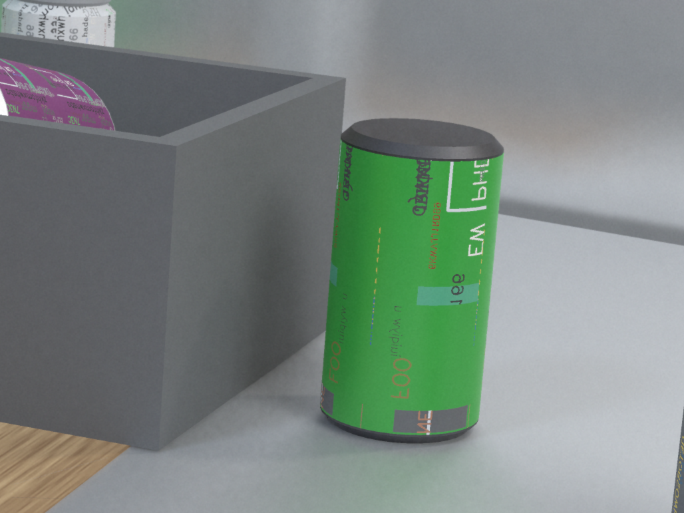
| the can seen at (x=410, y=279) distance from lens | 87.2 centimeters |
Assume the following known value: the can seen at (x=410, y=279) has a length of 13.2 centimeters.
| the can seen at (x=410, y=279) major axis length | 13.2 centimeters |
